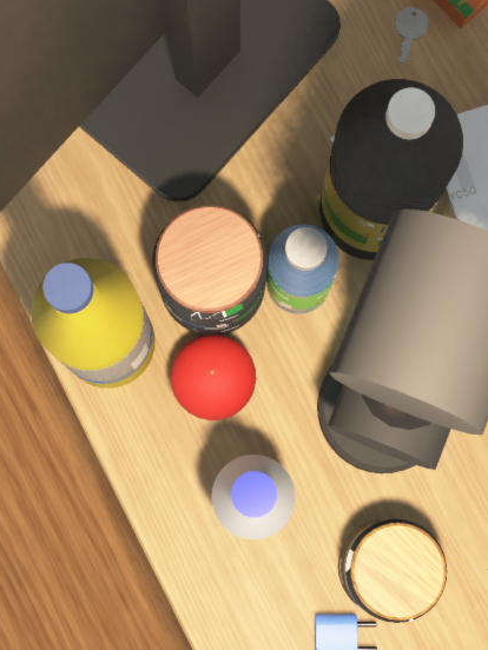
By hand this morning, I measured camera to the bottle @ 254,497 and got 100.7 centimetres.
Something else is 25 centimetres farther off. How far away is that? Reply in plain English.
Going by the figure you gave, it's 125.7 centimetres.

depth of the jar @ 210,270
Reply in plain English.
The distance from the camera to the jar @ 210,270 is 112.6 centimetres.

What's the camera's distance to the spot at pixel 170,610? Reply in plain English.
The distance from the camera to the spot at pixel 170,610 is 187.7 centimetres.

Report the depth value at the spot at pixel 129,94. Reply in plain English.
The depth of the spot at pixel 129,94 is 126.5 centimetres.

